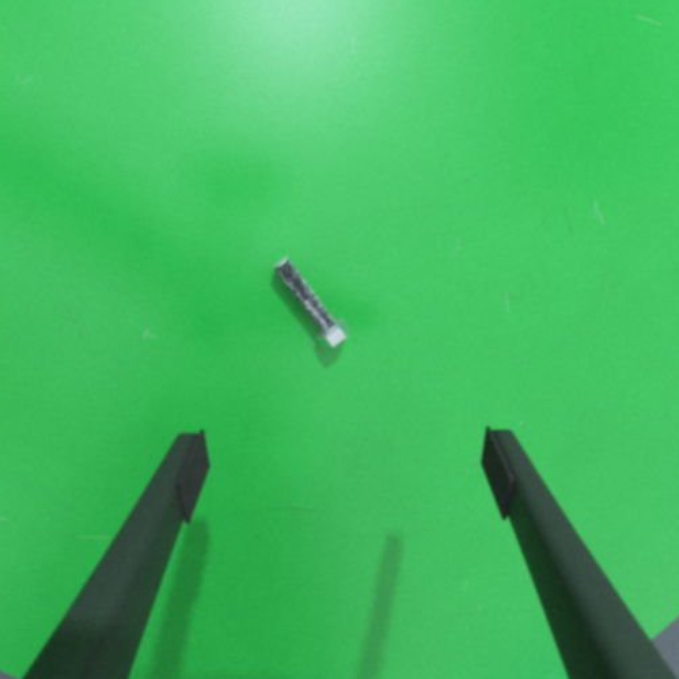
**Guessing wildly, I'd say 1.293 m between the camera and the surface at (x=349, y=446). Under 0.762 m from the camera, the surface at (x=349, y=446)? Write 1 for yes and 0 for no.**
1

